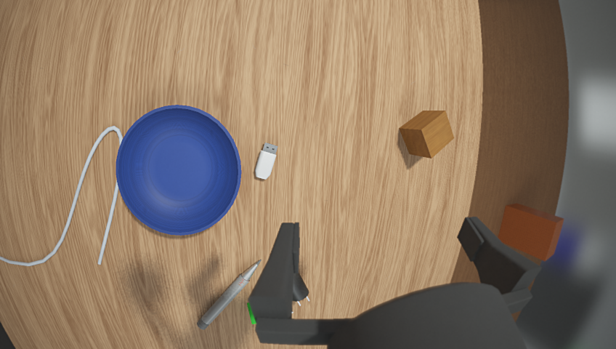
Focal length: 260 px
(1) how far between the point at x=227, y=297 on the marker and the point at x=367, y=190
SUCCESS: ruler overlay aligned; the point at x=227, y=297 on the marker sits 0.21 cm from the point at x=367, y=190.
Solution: I think there's been a mix-up: it looks like 0.215 meters, not 0.21 cm.
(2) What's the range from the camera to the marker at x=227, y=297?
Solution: 0.273 meters
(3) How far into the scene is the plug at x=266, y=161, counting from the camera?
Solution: 0.264 meters
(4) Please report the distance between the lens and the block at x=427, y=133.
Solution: 0.287 meters
